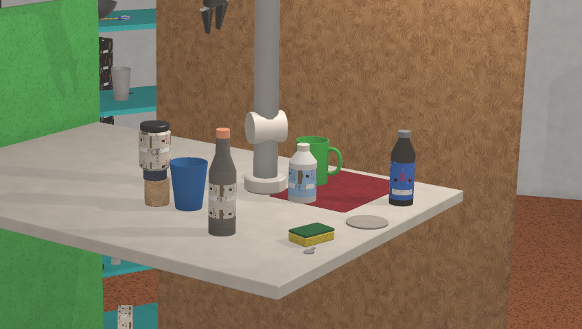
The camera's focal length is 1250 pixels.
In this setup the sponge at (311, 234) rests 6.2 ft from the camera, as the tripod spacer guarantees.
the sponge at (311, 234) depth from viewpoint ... 6.2 ft
